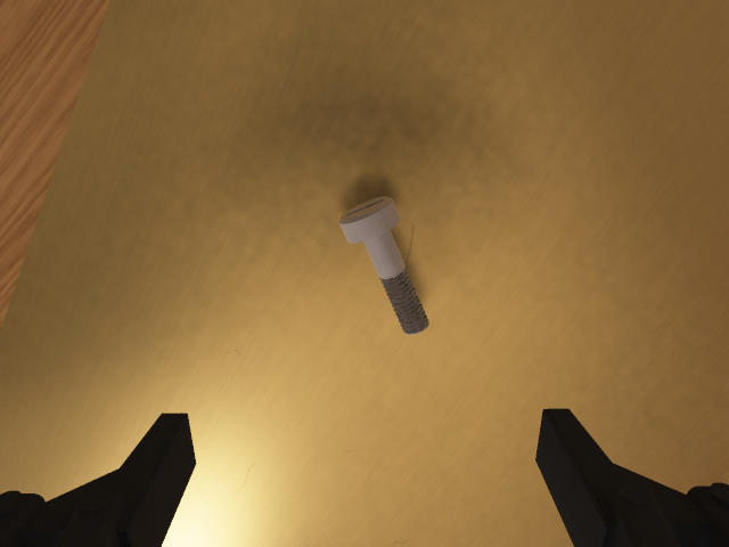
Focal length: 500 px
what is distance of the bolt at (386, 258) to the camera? 0.196 m
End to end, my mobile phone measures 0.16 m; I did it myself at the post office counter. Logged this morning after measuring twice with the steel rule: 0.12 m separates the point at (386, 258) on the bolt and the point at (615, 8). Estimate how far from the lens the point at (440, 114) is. 0.191 m
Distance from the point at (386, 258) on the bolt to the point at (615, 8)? 0.12 m
